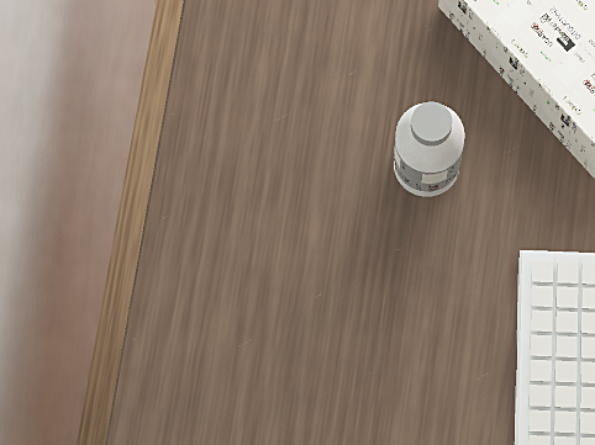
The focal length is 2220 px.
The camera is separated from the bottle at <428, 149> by 1.62m.
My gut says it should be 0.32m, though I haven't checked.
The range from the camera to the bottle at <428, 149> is 1.62m.
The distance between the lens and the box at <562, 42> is 1.67m.
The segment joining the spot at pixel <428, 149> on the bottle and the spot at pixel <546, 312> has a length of 0.16m.
